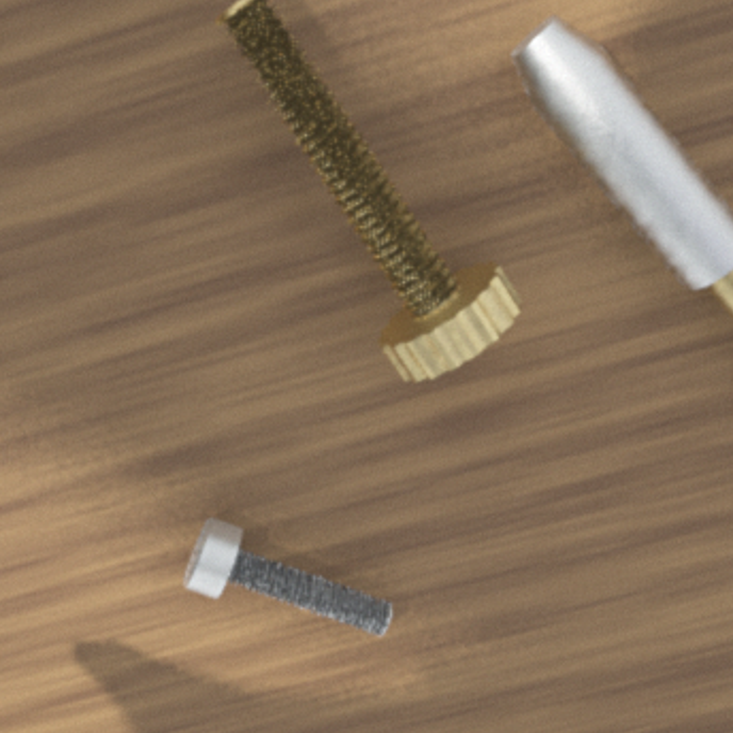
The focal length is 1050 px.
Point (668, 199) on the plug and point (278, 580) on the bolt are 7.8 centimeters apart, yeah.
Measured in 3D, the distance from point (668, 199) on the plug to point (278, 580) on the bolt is 7.8 centimeters.
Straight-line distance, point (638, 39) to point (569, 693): 10.4 centimeters.
